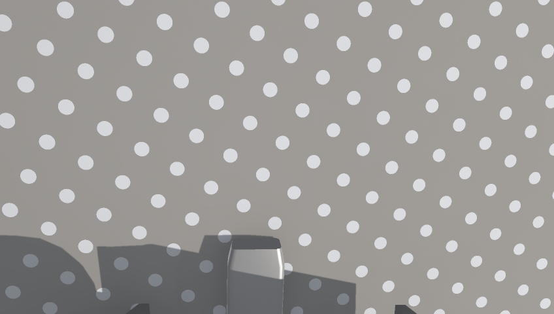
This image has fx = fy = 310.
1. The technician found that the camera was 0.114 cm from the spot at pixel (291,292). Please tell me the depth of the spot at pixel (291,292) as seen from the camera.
Roughly 0.114 meters. The 0.114 cm figure must have the wrong number or unit.
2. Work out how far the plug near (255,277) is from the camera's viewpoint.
0.101 meters
